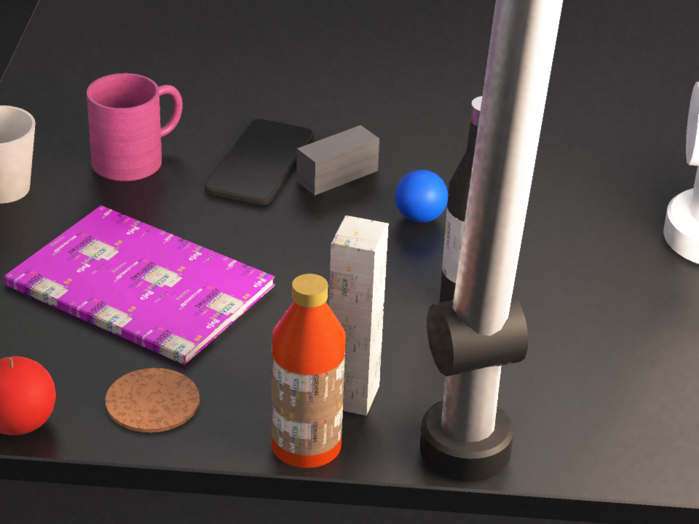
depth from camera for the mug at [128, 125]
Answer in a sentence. The z-distance from the camera to the mug at [128, 125] is 1.81 meters.
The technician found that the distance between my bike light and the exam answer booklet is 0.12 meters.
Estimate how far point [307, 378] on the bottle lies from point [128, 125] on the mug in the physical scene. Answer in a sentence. A straight line from point [128, 125] on the mug to point [307, 378] on the bottle would be 0.5 meters long.
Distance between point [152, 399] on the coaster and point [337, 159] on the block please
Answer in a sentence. Taking depth into account, point [152, 399] on the coaster and point [337, 159] on the block are 0.41 meters apart.
